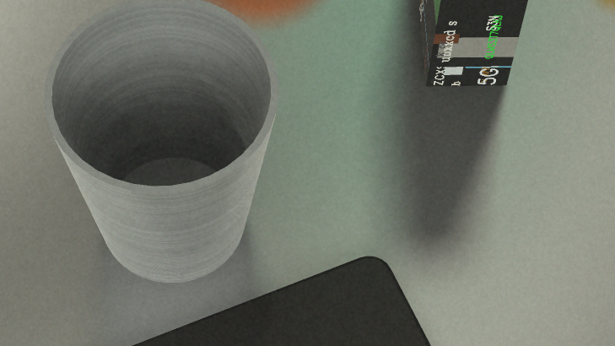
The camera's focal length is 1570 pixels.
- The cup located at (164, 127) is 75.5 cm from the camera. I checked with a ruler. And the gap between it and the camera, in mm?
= 755
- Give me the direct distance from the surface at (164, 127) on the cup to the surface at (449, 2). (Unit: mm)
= 148
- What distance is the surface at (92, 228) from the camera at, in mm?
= 758
